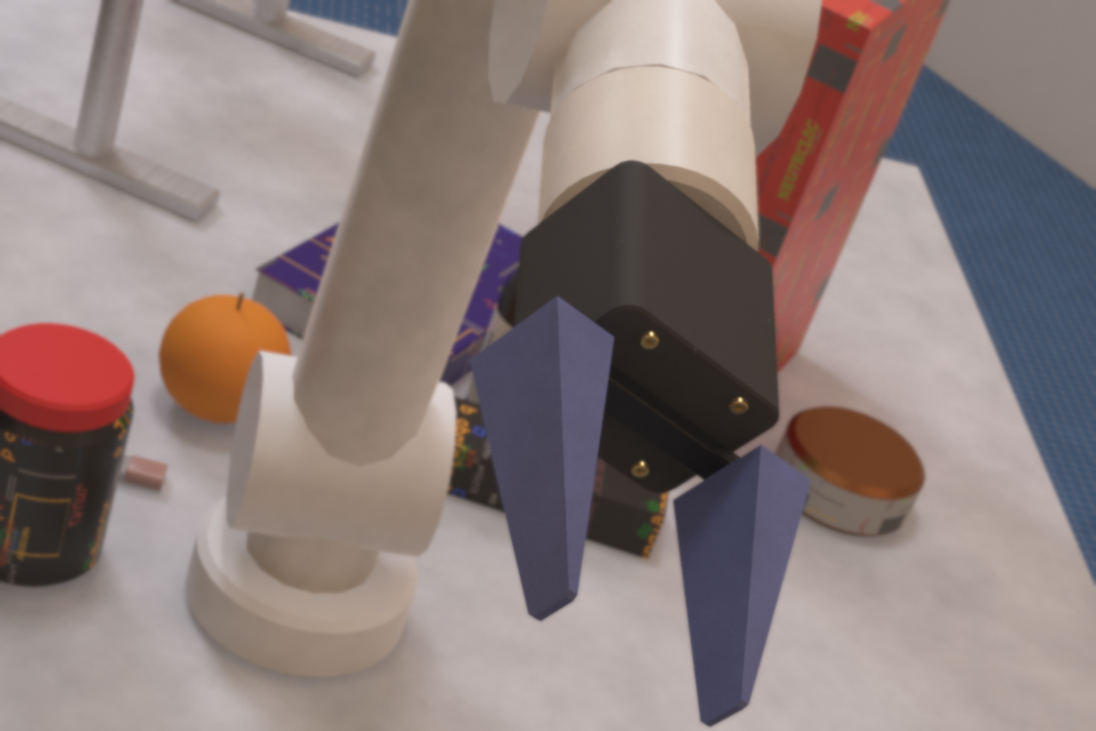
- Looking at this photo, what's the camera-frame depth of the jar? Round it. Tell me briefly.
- Depth: 35 inches.
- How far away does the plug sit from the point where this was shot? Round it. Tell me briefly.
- About 40 inches from the camera.
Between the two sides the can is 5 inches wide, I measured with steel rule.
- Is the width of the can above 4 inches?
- yes
